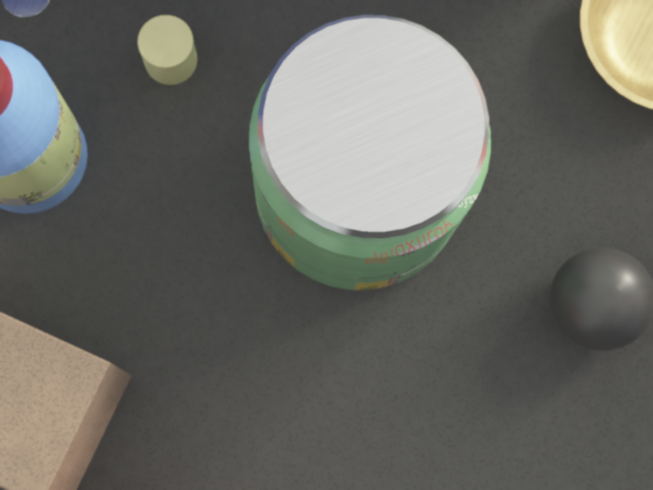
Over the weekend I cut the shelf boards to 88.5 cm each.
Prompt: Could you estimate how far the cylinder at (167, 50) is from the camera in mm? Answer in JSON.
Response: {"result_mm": 495}

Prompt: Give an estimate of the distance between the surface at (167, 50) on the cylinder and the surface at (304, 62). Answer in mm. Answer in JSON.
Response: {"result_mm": 103}

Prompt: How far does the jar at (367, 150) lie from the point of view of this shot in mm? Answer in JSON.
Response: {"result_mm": 407}

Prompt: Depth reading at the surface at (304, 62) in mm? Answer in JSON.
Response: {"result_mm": 413}

